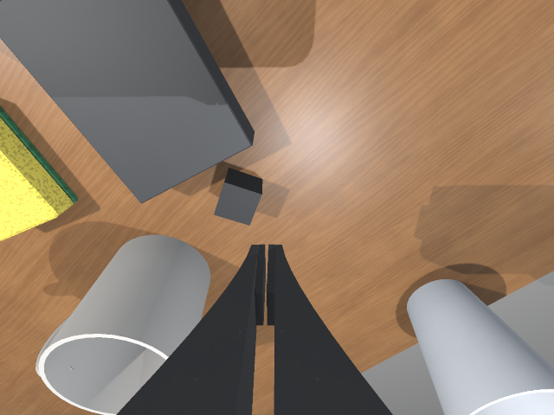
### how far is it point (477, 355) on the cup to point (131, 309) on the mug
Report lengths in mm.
Around 243 mm.

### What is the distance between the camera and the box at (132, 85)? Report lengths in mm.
I'd say 164 mm.

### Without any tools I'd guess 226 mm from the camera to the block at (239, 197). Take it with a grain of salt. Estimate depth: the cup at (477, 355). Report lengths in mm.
I'd say 213 mm.

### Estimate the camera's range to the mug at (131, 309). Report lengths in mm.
That's 185 mm.

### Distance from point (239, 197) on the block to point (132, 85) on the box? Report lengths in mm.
It comes to 93 mm.

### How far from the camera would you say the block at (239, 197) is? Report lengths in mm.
The block at (239, 197) sits about 208 mm away.

